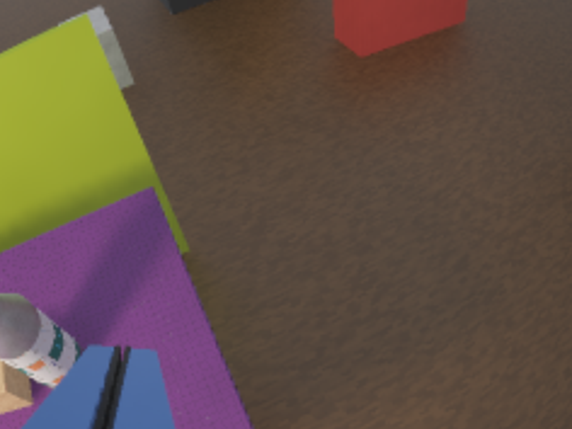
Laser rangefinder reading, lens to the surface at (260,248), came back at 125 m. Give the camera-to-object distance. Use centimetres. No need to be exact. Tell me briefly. That 125 m doesn't fit this picture. I'd estimate 125 cm.
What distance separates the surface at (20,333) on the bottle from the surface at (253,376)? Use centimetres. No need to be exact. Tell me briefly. About 78 cm.
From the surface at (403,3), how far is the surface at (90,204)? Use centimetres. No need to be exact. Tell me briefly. About 146 cm apart.
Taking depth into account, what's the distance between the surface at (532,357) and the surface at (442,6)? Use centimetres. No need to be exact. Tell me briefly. About 148 cm apart.
